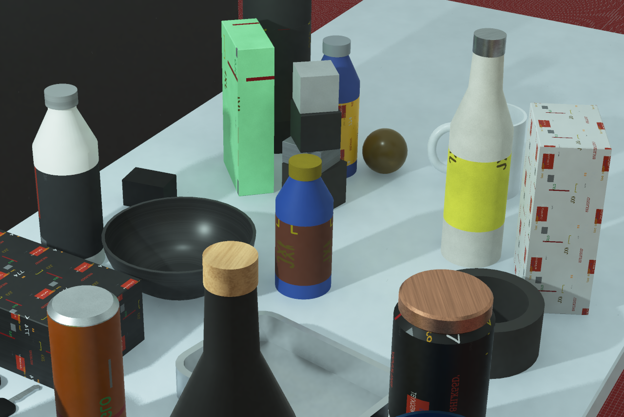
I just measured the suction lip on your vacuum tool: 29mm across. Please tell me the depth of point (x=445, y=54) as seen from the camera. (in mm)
1759
